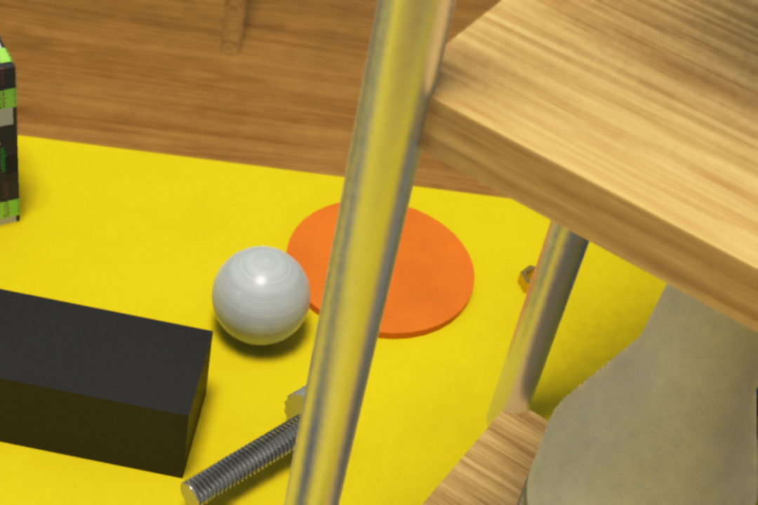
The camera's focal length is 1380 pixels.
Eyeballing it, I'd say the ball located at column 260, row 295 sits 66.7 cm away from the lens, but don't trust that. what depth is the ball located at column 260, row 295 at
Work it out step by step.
Real span ≈ 4.2 cm
Edges: (226, 261), (296, 330)
Span in pixels = √((296 - 226)² + (330 - 261)²) = 98 px
Depth = focal length · real span / span in pixels = 1380 · 4.2 / 98 = 59.1 cm
